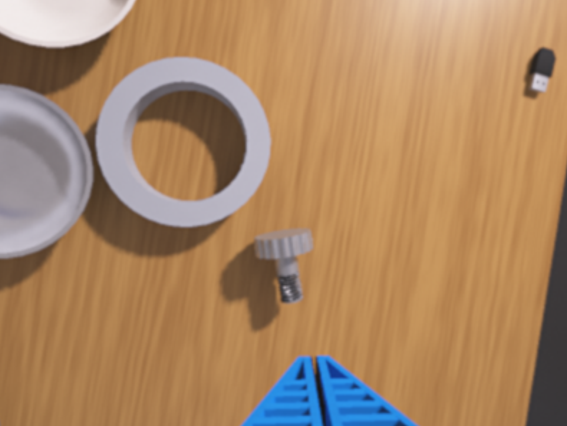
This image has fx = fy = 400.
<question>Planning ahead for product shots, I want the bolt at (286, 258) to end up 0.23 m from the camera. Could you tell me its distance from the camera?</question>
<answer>approx. 0.264 m</answer>
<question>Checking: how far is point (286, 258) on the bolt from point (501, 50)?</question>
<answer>approx. 0.232 m</answer>
